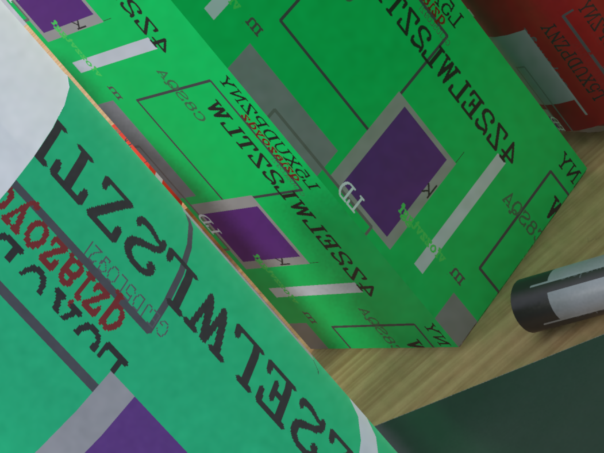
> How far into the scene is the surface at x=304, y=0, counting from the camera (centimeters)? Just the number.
43.3
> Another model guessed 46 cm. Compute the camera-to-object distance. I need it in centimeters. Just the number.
43.3
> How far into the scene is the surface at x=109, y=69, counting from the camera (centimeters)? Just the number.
45.6
